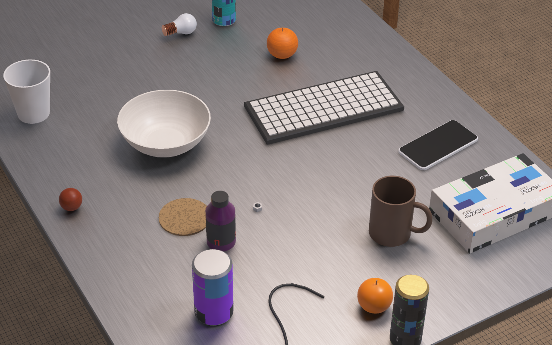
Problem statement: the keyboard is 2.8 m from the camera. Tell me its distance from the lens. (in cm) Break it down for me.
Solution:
Depth ≈ 280.0 cm (from the question)
So the depth is 280.0 cm.
